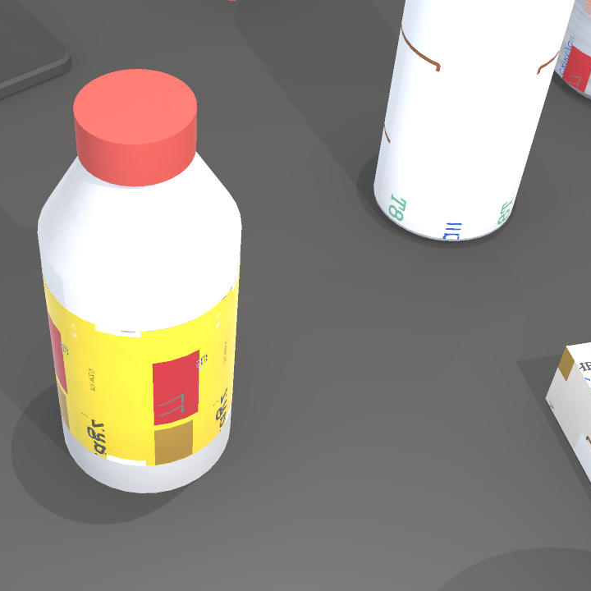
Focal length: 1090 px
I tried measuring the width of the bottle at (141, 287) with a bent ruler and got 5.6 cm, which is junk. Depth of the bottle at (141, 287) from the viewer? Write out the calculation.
Real size ≈ 5.2 cm
Endpoints: (43, 281), (238, 281)
Size in pixels = 238 − 43 = 195 px
Distance from the camera = focal length × real size / size in pixels = 1090 × 5.2 / 195 = 29.1 cm
